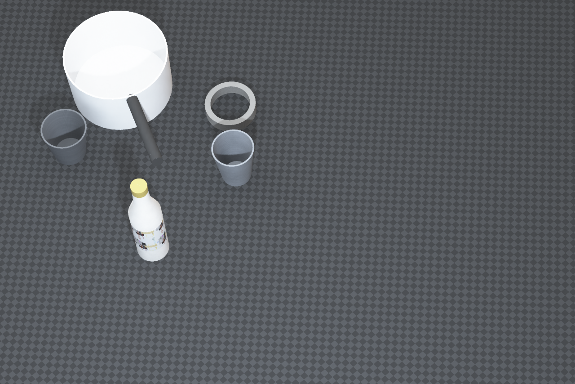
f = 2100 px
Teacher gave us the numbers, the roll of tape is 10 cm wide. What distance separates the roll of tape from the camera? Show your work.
Physical size: about 10.0 cm, as given
Edges: (205, 108), (255, 103)
Size in the image = sqrt((255 - 205)^2 + (108 - 103)^2) = 50 px
Distance from the camera = focal length * physical size / size in the image = 2100 * 10.0 / 50 = 420.0 cm
